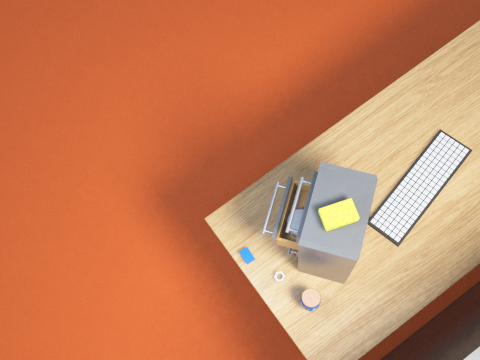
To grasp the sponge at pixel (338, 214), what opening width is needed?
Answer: I'd put it at 0.2 feet.
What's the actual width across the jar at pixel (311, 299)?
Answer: Approximately 0.2 feet.
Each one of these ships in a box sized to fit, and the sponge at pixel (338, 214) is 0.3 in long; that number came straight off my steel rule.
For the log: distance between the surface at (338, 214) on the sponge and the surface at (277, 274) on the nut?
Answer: My estimate is 1.6 feet.
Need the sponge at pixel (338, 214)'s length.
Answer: I think there's been a mix-up: it looks like 0.3 feet, not 0.3 in.
